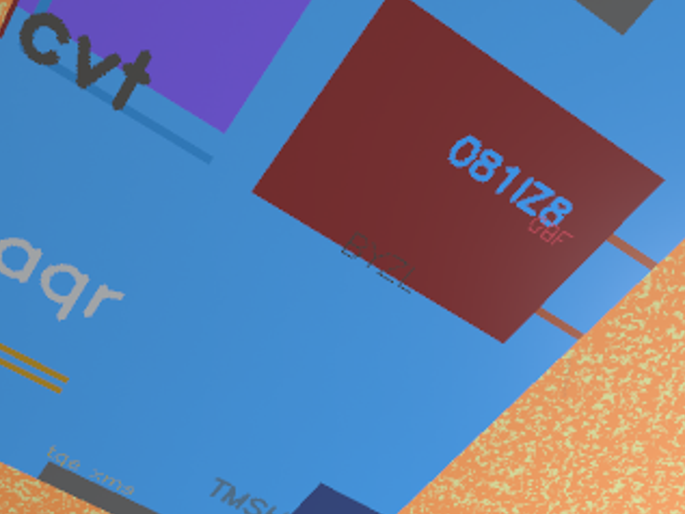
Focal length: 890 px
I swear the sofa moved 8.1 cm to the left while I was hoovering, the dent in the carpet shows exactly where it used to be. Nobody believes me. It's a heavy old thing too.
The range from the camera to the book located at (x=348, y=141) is 15.6 cm.
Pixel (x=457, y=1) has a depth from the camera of 14.4 cm.
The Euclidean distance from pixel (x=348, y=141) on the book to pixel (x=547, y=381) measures 9.4 cm.
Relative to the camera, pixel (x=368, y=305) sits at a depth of 17.3 cm.
